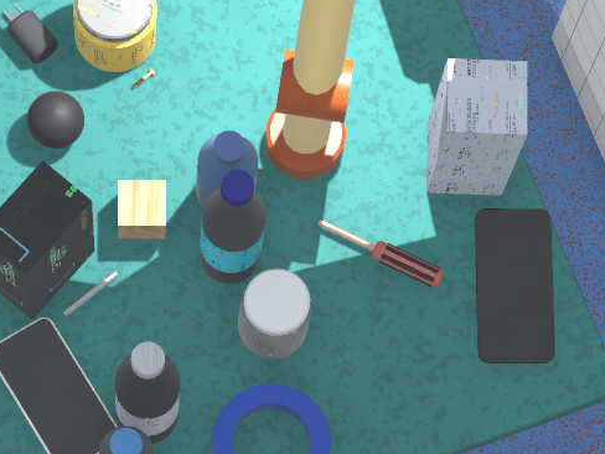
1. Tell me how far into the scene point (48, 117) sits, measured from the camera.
274 centimeters
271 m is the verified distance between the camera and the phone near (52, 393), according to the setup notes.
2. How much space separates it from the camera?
Roughly 271 centimeters. The 271 m figure must have the wrong number or unit.
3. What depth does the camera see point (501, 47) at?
380 centimeters
